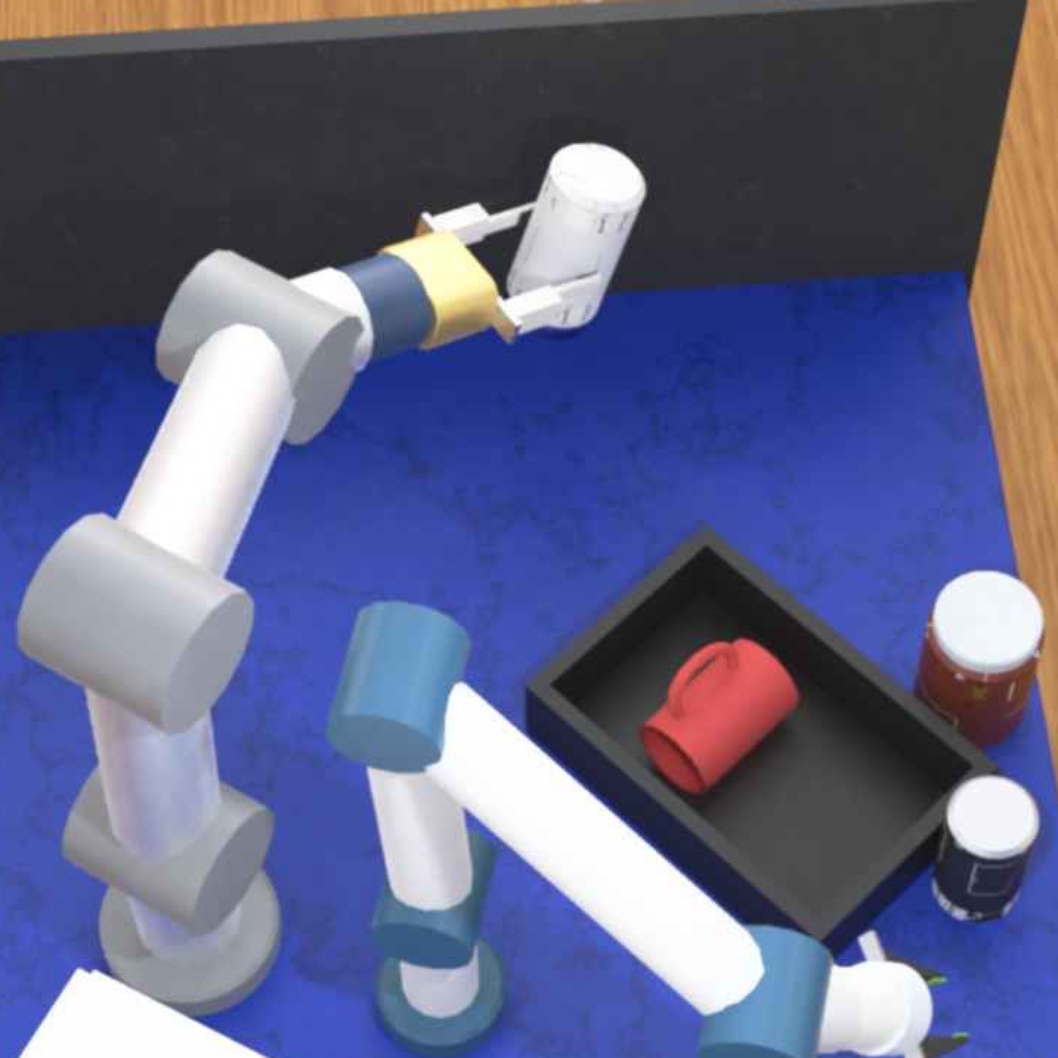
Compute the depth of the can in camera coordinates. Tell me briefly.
The depth is 7.4 ft.
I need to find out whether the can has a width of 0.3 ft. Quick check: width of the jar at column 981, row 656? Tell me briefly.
It measures about 0.3 ft.
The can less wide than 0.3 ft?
yes
